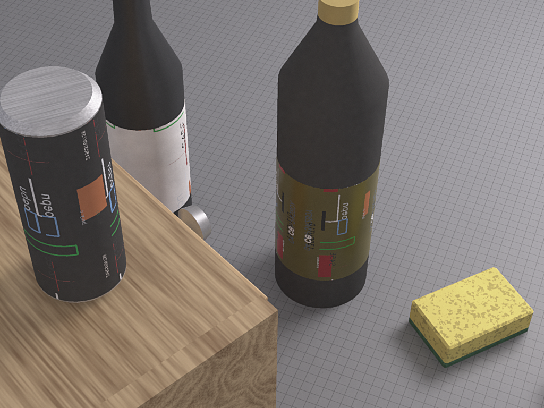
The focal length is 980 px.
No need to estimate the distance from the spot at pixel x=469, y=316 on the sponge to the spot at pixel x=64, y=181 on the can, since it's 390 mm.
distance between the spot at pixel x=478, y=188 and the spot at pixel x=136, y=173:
295 mm
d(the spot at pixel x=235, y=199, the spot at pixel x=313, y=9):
288 mm
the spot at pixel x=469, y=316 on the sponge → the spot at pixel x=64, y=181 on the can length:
390 mm
